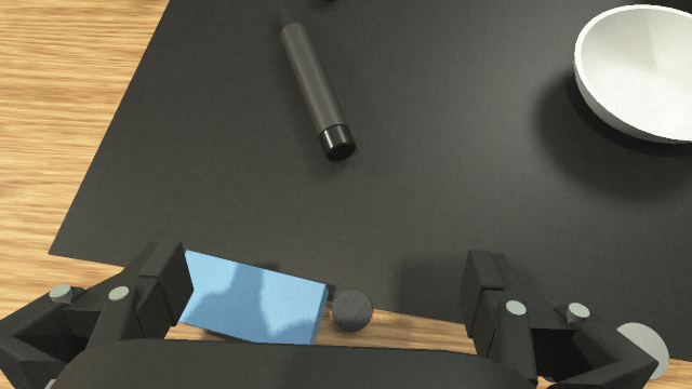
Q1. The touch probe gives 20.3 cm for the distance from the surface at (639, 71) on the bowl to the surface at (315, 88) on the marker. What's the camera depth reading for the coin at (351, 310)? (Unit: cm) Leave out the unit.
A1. 19.6

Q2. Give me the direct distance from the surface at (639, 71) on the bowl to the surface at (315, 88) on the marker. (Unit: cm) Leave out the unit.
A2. 20.3

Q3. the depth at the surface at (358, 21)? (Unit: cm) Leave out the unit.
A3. 27.8

